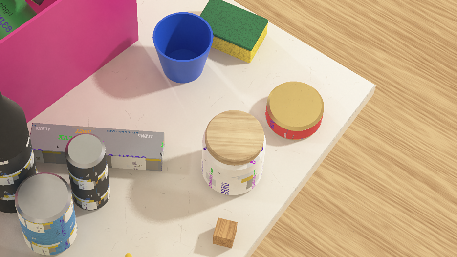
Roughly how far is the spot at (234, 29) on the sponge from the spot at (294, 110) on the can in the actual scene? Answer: 0.5 feet
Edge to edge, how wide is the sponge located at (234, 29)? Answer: 0.3 feet
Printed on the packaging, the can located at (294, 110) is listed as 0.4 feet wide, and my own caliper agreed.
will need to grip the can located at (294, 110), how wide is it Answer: 0.4 feet
